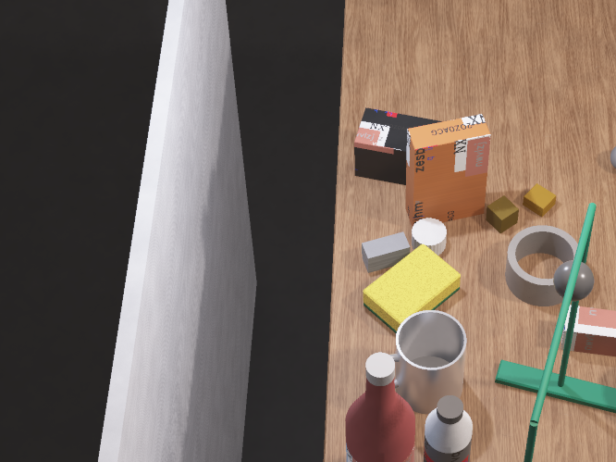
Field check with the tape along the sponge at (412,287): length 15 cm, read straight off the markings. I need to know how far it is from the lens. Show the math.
Real size ~ 15.0 cm (as stated)
Endpoints: (376, 317), (446, 262)
Size in the image = sqrt((446 - 376)**2 + (317 - 262)**2) = 89 px
Focal length ~ 1490 px
Depth = focal length * real size / size in the image = 1490 * 15.0 / 89 = 251.1 cm
